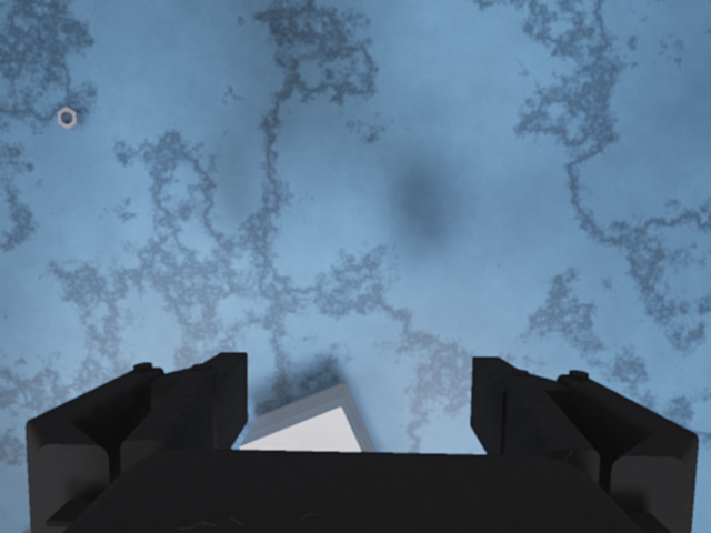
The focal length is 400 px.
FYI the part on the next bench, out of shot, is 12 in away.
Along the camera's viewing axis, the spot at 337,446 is 7.5 in out.
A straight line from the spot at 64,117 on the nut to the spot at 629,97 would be 11.3 in long.
